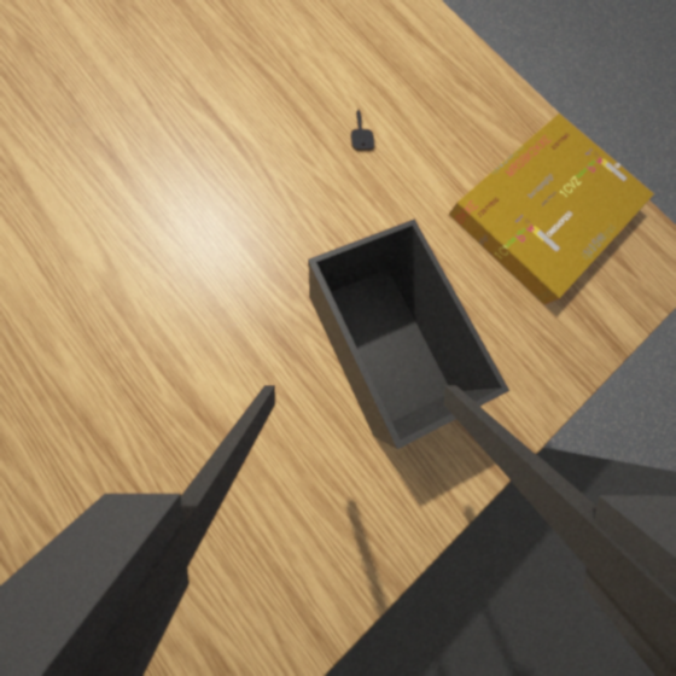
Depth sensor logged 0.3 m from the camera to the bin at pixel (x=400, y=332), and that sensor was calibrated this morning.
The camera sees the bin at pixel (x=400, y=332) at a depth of 0.3 m.
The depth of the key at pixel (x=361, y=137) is 0.347 m.
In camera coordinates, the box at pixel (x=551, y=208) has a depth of 0.324 m.
